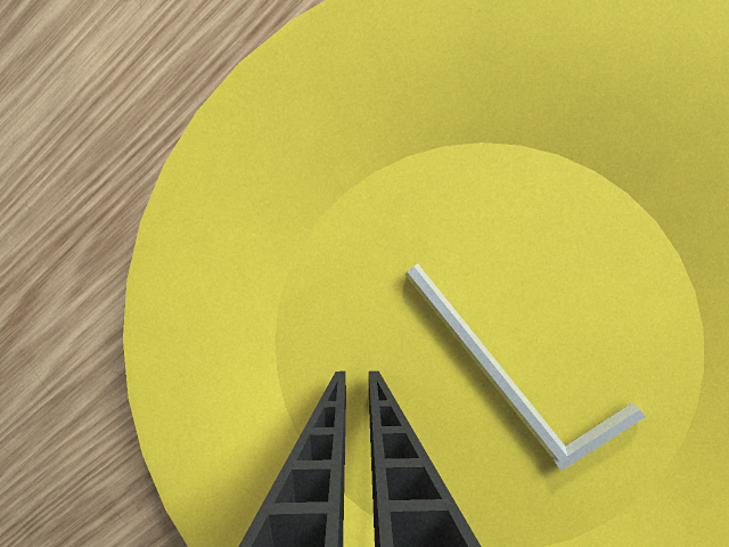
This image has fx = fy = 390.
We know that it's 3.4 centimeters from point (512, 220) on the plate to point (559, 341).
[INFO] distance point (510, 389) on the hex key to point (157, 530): 12.2 centimeters
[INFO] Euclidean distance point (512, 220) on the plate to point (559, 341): 3.4 centimeters
